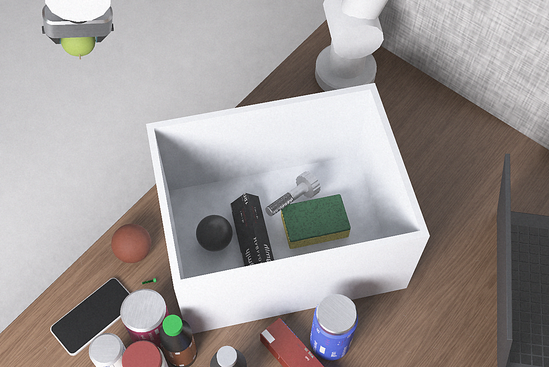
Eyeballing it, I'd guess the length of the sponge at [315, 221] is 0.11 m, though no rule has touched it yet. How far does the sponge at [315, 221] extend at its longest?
about 0.118 m
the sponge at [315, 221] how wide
about 0.081 m
